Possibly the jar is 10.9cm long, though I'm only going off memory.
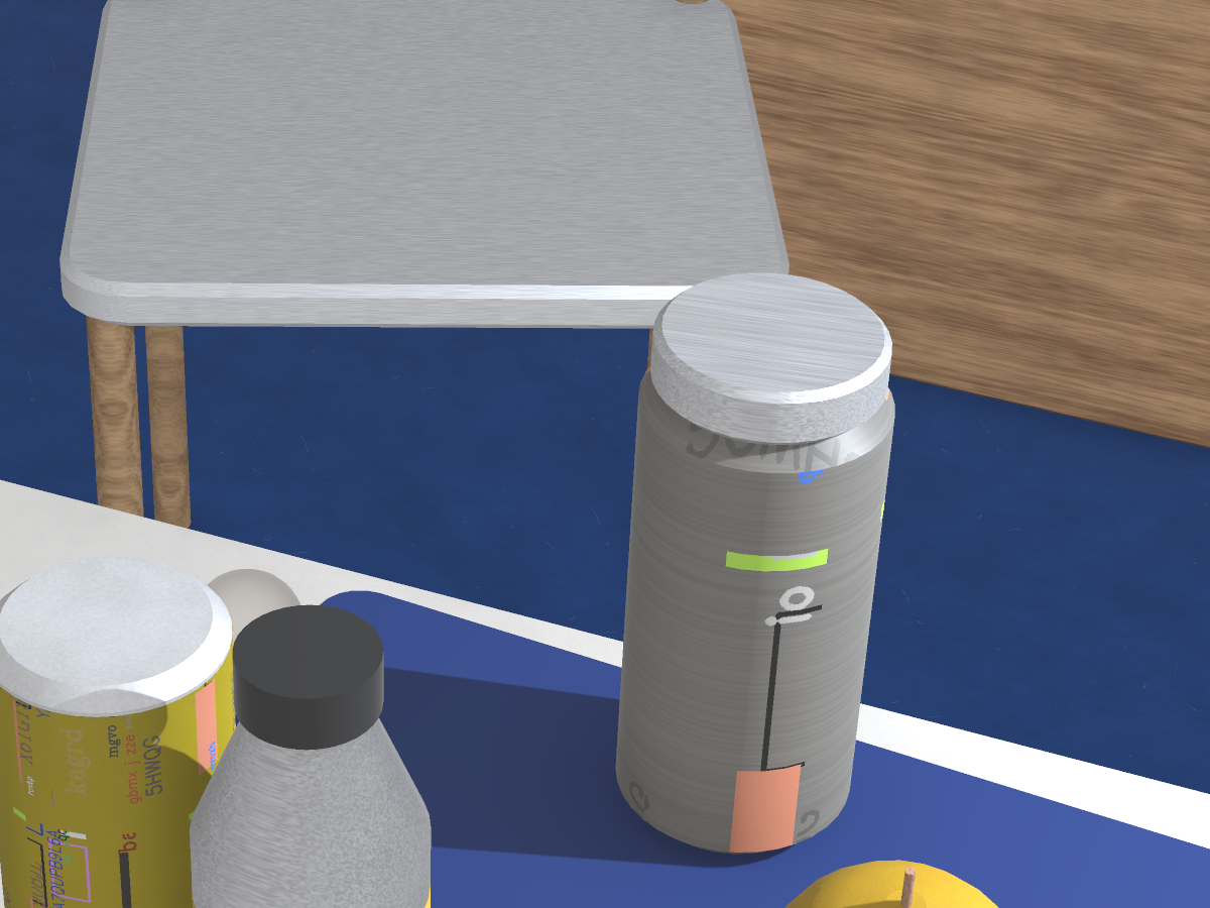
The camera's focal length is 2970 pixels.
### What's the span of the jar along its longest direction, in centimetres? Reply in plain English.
Probably 15.2 centimeters.

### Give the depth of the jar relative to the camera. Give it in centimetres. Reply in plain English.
About 71.5 centimeters.

